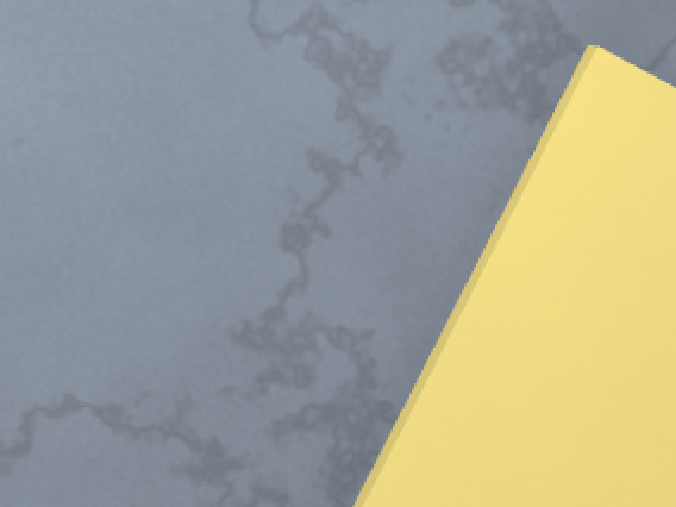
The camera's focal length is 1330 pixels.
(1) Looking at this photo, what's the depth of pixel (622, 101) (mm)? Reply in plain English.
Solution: The camera sees pixel (622, 101) at a depth of 178 millimeters.
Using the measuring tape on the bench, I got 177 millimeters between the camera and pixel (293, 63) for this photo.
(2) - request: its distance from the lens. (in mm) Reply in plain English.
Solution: The distance from the camera to pixel (293, 63) is 177 millimeters.
